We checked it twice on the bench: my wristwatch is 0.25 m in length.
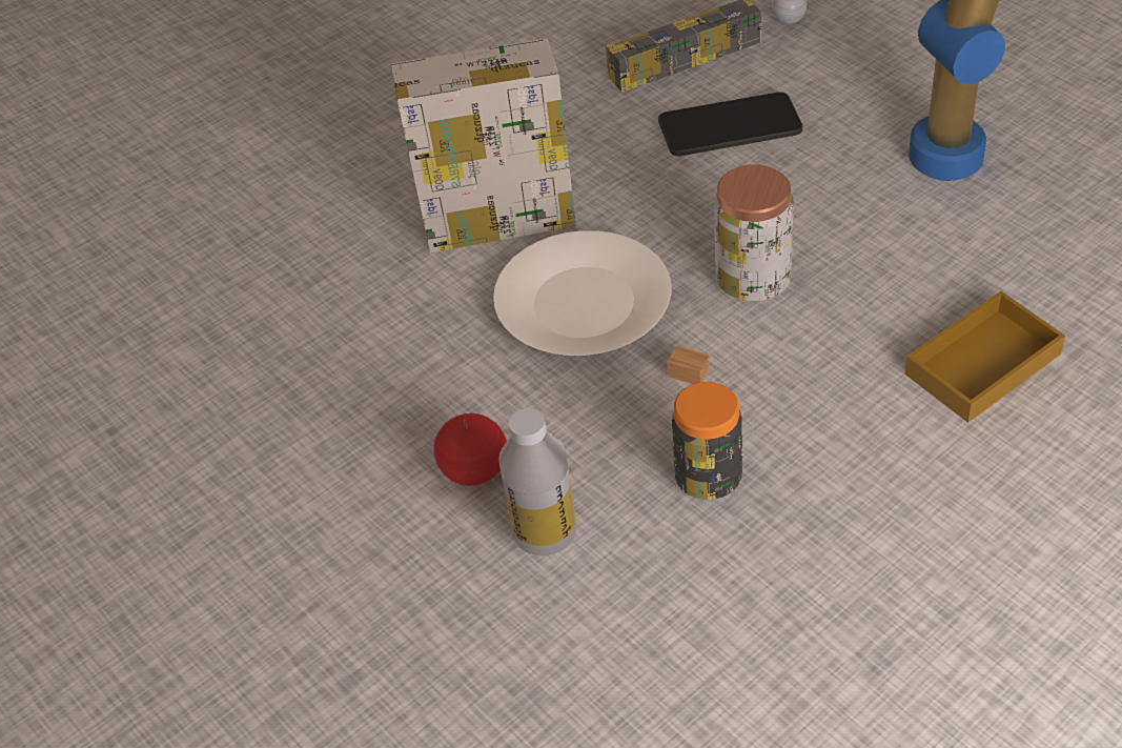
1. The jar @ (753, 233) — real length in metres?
0.14 m
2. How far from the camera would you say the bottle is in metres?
1.26 m
